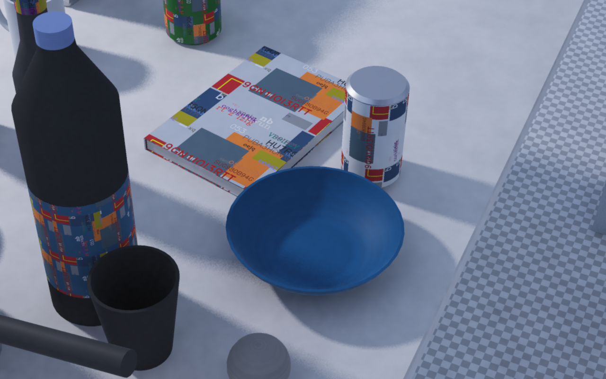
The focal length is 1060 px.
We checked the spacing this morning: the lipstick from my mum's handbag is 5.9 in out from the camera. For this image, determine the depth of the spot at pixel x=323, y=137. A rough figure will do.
47 in
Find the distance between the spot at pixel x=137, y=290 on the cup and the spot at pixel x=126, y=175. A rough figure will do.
5 in
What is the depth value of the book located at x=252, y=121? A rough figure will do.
47 in
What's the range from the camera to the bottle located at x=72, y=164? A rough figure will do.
34 in
